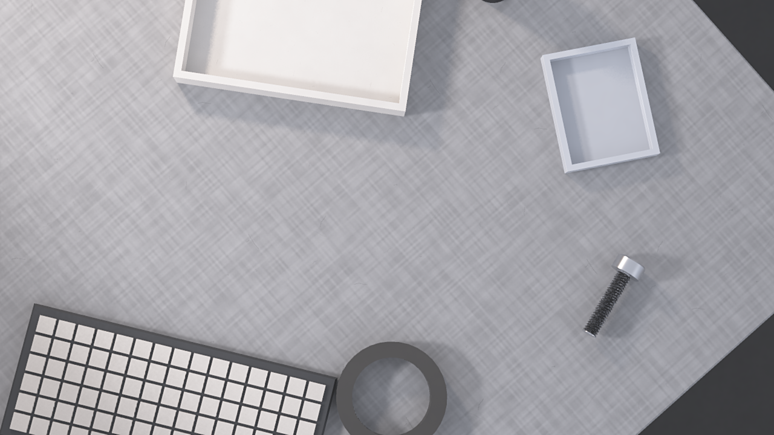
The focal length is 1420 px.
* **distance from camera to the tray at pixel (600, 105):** 1.41 metres.
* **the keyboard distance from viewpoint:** 1.35 metres.
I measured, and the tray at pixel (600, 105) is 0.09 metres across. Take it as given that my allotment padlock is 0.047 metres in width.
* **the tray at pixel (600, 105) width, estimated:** 0.09 metres.
